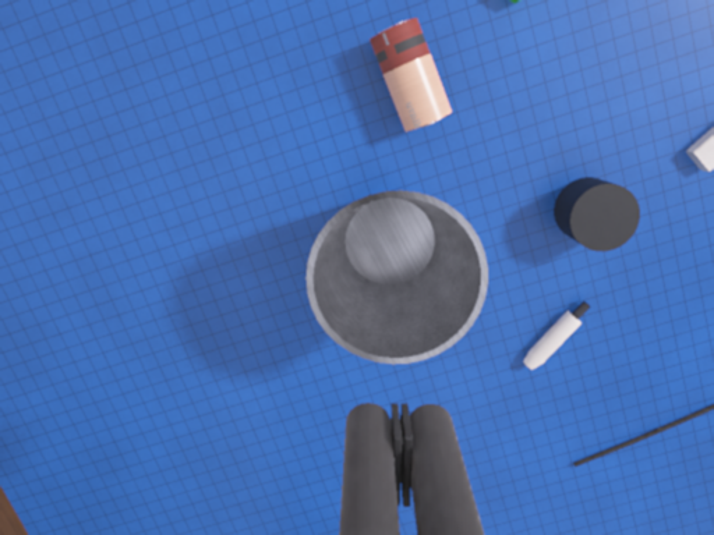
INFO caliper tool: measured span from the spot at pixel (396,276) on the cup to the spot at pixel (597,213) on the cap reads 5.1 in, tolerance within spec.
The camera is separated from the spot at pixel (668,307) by 15.8 in.
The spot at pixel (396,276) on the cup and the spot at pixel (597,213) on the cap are 5.1 in apart.
